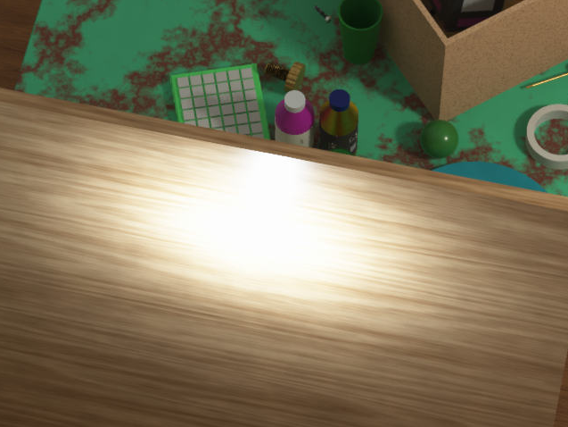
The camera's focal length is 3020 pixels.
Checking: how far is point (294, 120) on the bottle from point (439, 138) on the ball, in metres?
0.22 metres.
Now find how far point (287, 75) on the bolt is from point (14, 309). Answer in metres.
0.53 metres.
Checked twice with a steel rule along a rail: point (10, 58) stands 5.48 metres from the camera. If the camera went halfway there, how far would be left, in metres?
2.74 metres.
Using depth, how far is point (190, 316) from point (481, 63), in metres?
0.56 metres.
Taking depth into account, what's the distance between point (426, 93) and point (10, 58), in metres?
1.27 metres.
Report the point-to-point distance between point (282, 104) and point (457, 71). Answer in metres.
0.26 metres.
